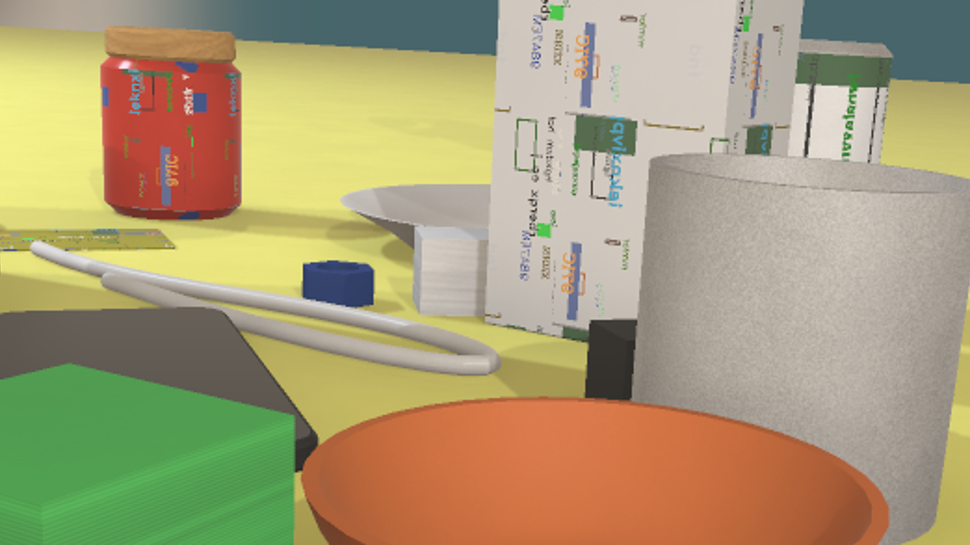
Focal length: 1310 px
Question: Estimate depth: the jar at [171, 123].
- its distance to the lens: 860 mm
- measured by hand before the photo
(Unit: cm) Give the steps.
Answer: Distance from the camera ~ 86.0 cm (given)
No estimate is needed, so the answer is 86.0 cm.
